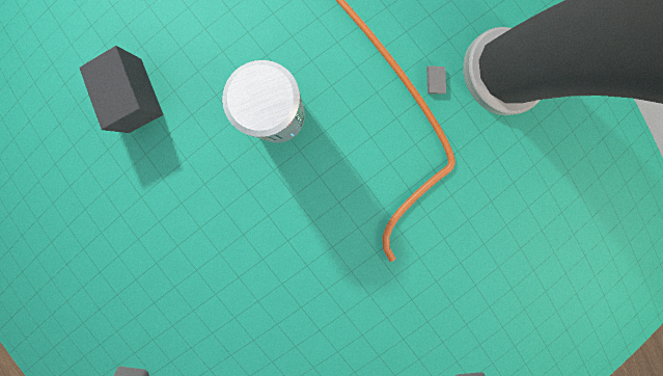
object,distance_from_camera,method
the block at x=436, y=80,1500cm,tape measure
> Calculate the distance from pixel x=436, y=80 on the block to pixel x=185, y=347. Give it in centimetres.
38.2cm
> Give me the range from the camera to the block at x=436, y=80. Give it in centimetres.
That 1500cm doesn't fit this picture. I'd estimate 41.2cm.
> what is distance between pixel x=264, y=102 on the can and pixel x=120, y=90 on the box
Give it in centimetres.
15.8cm
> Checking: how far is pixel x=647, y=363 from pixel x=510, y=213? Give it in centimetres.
163.1cm
